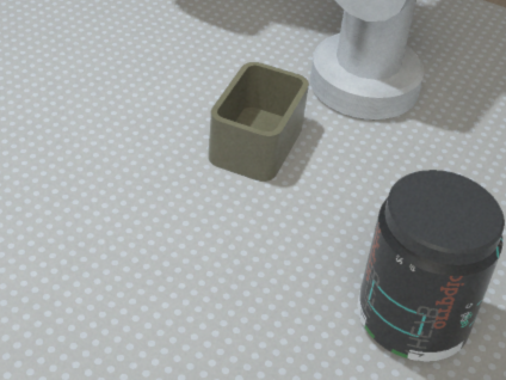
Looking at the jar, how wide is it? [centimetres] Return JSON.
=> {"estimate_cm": 8.2}
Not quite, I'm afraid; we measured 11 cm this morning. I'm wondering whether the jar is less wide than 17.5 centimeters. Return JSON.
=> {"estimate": true}
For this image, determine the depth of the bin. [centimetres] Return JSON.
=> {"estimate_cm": 115.8}
